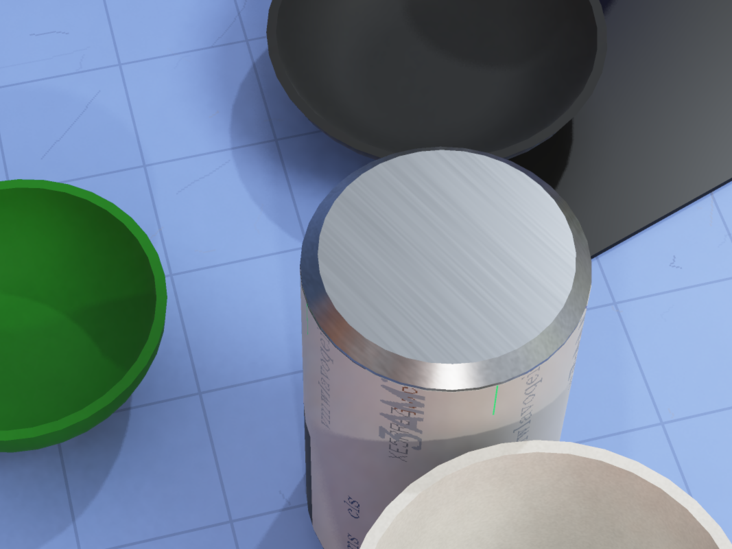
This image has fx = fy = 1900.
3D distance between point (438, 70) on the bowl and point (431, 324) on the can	204 mm
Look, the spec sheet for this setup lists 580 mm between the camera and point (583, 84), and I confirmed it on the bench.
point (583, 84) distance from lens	580 mm
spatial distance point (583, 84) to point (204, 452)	162 mm
